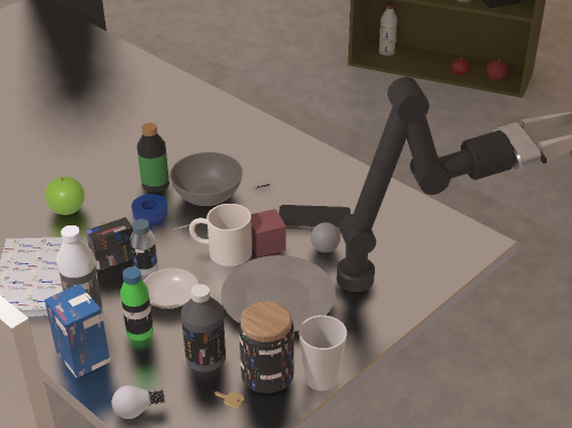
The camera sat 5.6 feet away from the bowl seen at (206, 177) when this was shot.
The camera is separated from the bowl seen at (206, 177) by 5.6 feet.
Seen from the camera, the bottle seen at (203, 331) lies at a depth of 4.3 feet.
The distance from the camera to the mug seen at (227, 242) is 4.9 feet.
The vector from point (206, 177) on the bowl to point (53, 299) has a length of 1.5 feet.
